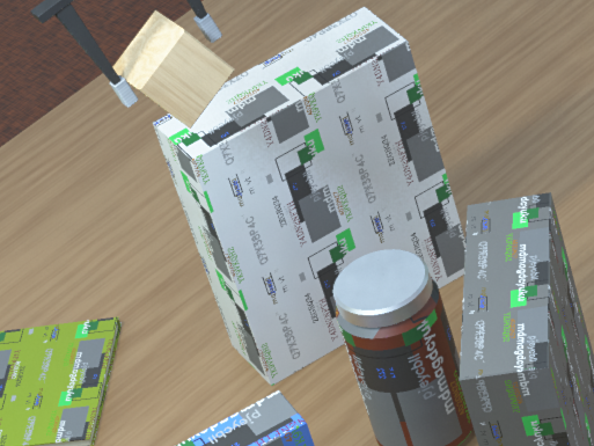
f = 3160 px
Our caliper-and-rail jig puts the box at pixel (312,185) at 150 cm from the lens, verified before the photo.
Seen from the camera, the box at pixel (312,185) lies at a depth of 150 cm.
